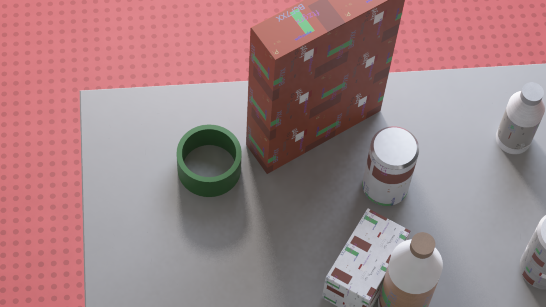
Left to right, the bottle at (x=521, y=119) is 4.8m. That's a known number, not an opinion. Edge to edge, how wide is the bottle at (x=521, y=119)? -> I think there's been a mix-up: it looks like 0.05m, not 4.8m.
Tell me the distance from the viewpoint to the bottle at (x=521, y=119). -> It's about 1.82m away.
